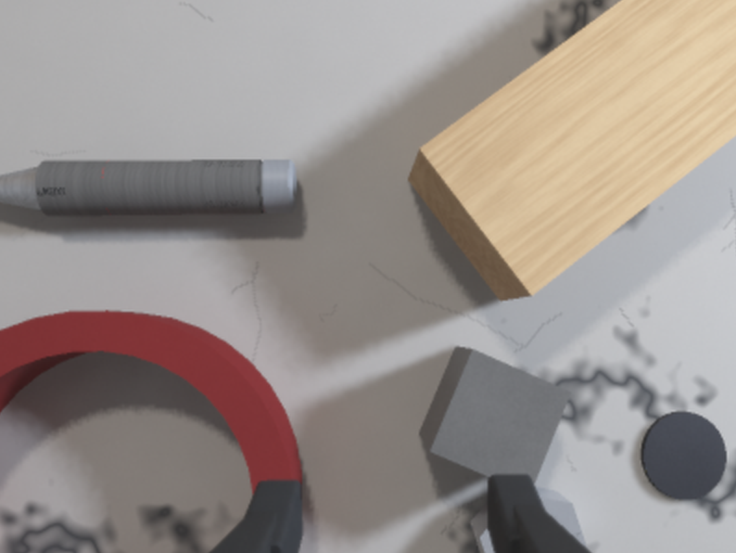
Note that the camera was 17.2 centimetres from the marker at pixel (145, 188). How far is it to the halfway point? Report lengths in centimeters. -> 8.6
